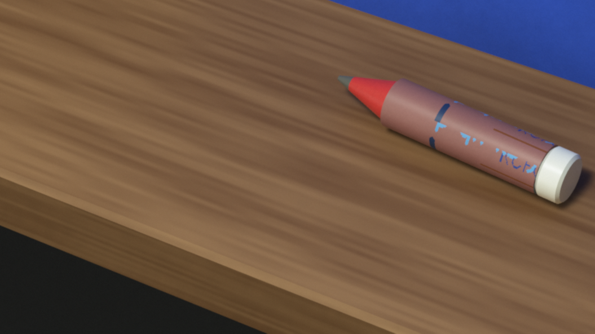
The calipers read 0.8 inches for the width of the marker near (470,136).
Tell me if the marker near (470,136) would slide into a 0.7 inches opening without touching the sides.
No
